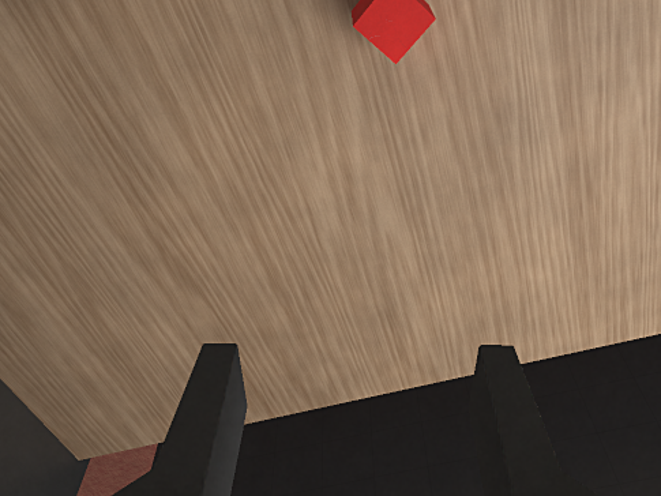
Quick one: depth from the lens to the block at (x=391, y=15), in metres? The block at (x=391, y=15) sits about 0.269 m away.
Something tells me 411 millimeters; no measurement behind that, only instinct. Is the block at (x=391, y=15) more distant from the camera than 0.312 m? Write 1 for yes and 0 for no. 0
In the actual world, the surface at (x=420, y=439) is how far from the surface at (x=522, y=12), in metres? approx 0.391 m
